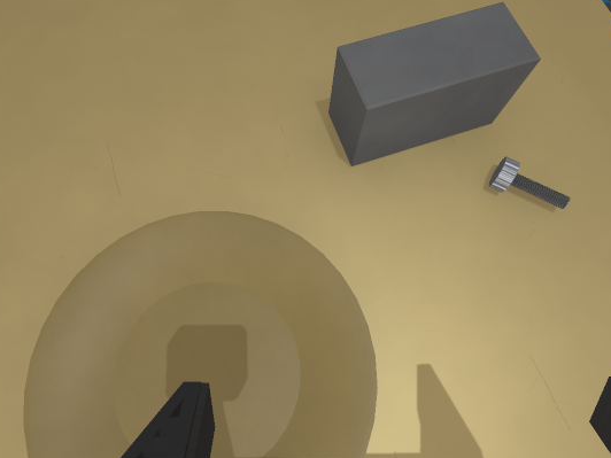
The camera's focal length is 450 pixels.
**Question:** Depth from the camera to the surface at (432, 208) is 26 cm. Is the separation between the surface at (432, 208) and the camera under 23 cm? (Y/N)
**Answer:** N

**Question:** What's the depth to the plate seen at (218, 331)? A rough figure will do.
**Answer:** 23 cm

